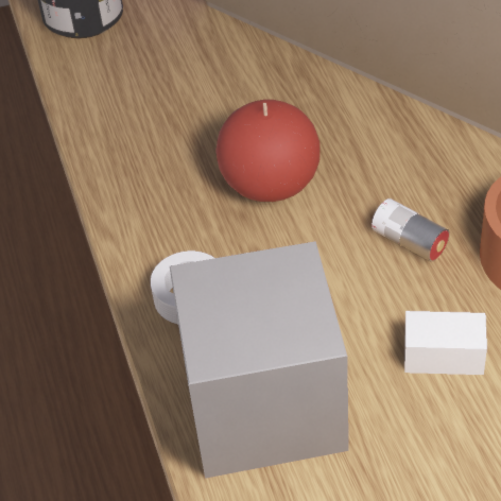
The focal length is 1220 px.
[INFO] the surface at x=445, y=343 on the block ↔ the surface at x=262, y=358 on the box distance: 14.6 cm.
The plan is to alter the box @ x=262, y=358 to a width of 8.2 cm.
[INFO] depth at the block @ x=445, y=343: 78.2 cm.
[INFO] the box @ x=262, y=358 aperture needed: 8.9 cm.
